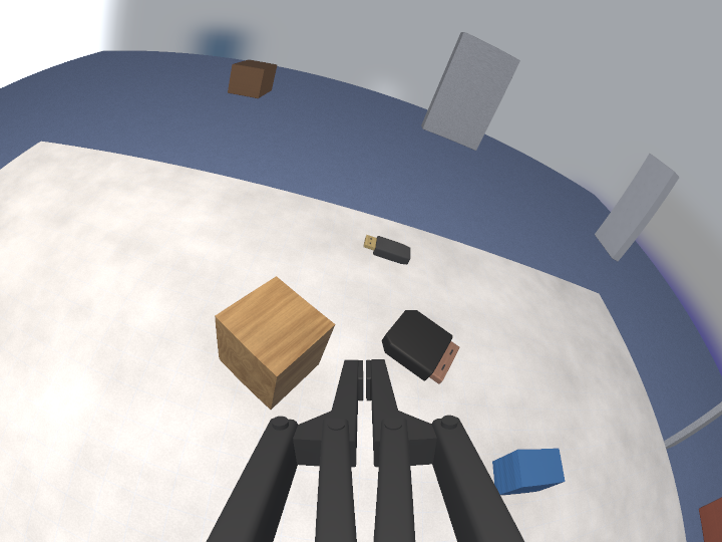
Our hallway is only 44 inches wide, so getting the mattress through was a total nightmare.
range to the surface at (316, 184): 59.9 inches
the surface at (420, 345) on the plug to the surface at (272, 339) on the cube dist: 3.7 inches
